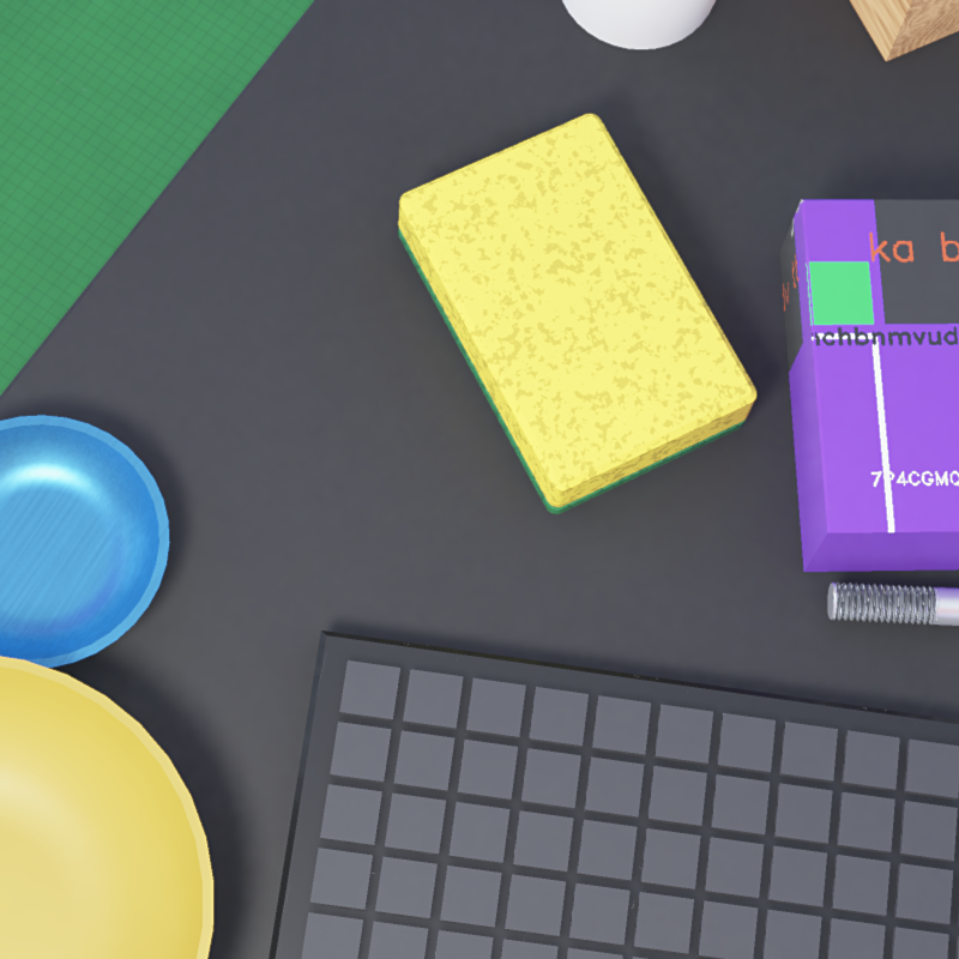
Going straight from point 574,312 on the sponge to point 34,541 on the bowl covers 18.1 cm.
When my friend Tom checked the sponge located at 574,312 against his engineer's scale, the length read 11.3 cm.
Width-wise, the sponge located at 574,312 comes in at 7.5 cm.
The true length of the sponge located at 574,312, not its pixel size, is 11.3 cm.
